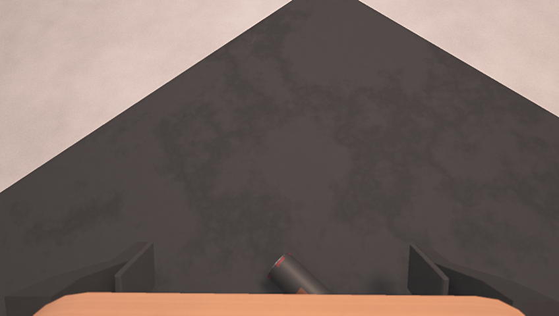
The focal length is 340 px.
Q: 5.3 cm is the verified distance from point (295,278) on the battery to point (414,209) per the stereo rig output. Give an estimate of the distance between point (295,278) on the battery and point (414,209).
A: 5.3 cm
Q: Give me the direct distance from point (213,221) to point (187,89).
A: 6.8 cm
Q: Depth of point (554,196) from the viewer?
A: 12.6 cm
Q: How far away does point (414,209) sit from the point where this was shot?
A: 12.6 cm
